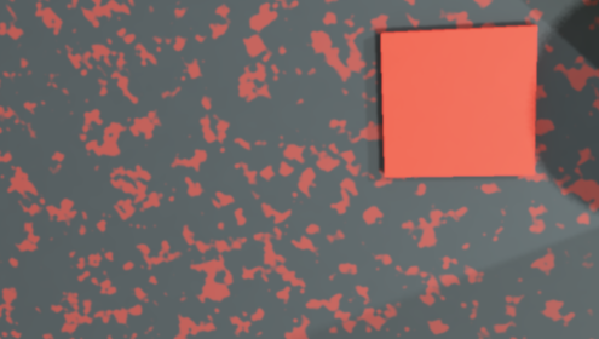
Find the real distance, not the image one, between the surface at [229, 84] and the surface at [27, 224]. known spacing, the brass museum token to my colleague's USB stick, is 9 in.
4.2 in
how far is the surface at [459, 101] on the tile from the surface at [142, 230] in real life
5.3 in
